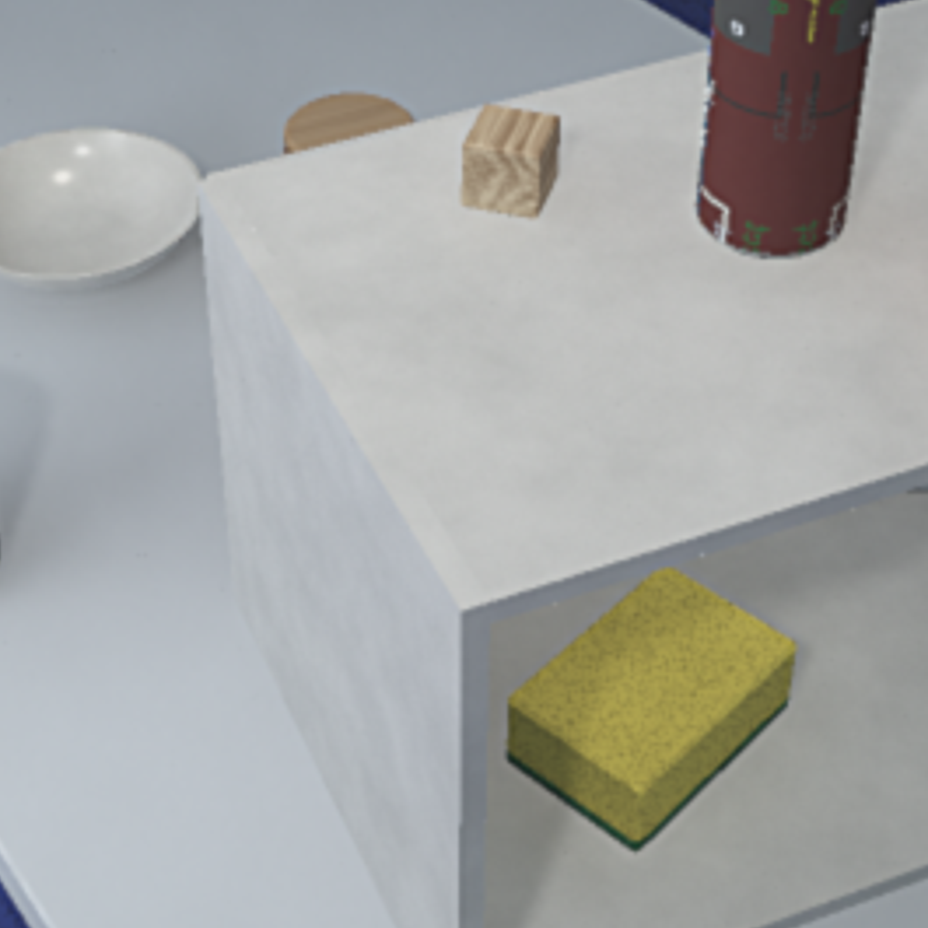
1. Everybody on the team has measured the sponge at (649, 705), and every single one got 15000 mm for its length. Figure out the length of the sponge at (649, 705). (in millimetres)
It looks closer to 108 mm, so I'd double-check that 15000 mm.
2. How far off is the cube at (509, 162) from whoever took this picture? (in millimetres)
734 mm
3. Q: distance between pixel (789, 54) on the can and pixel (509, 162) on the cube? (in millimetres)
114 mm
